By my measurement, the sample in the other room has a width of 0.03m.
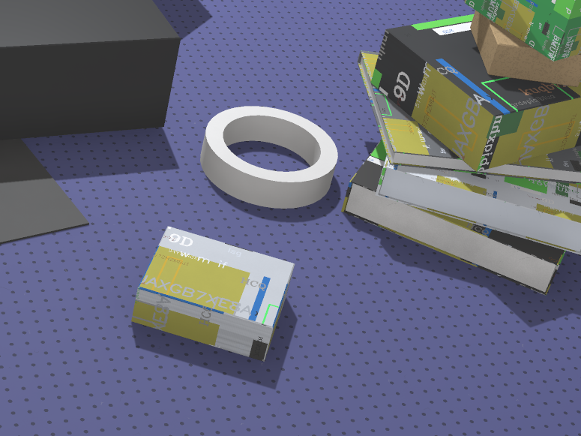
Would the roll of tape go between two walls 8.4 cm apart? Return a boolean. False
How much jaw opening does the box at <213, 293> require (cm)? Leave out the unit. 9
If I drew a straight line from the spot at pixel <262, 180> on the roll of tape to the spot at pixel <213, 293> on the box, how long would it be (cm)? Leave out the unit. 15.3
